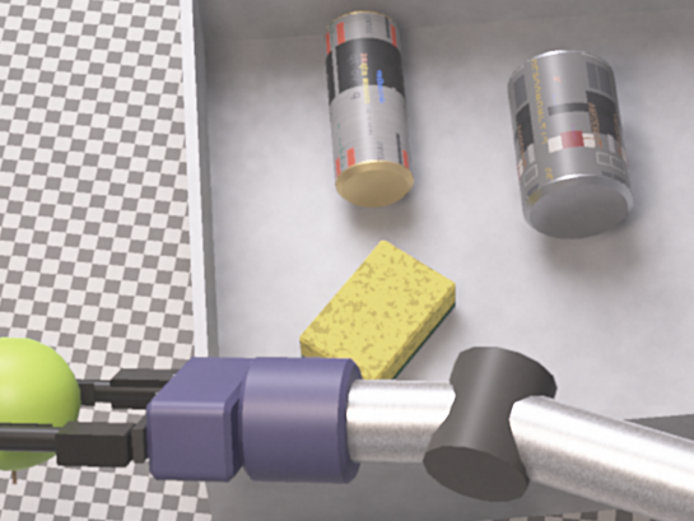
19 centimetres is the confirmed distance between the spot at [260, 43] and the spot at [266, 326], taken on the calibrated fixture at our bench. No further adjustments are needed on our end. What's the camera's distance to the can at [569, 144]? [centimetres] ~133 centimetres
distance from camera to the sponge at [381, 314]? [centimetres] ~133 centimetres
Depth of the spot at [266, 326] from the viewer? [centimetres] ~135 centimetres
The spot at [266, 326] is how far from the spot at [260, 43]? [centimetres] 19 centimetres
